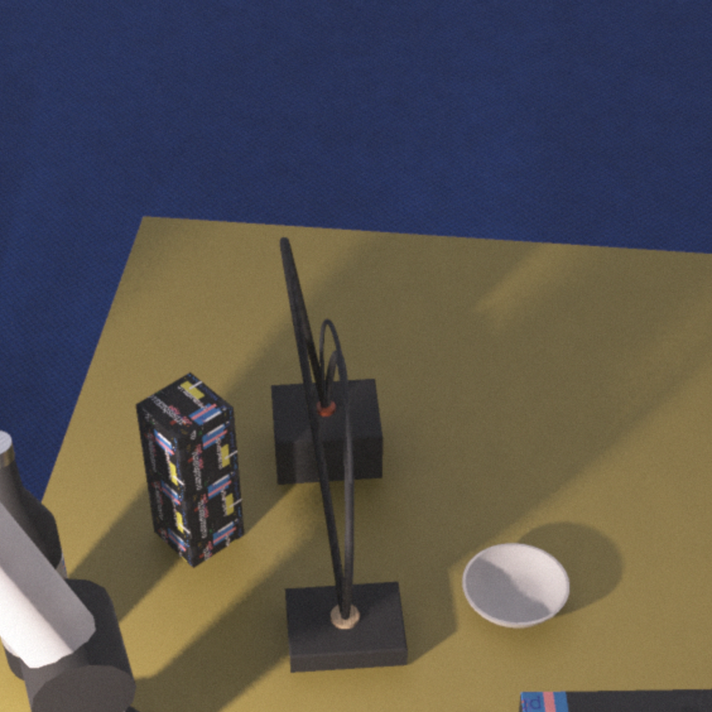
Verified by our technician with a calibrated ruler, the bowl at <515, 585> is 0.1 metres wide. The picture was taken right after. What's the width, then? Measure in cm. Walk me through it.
True span: about 10.0 cm (given)
There's nothing to calculate: the width is 10.0 cm.
